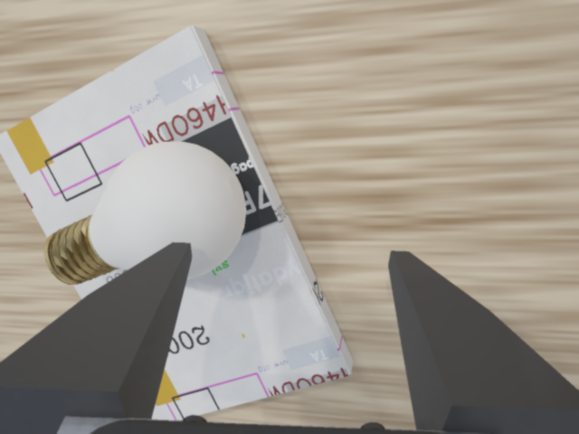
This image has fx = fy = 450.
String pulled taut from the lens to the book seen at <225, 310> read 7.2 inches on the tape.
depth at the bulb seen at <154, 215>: 5 inches
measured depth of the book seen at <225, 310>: 7.2 inches
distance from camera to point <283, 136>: 6.7 inches
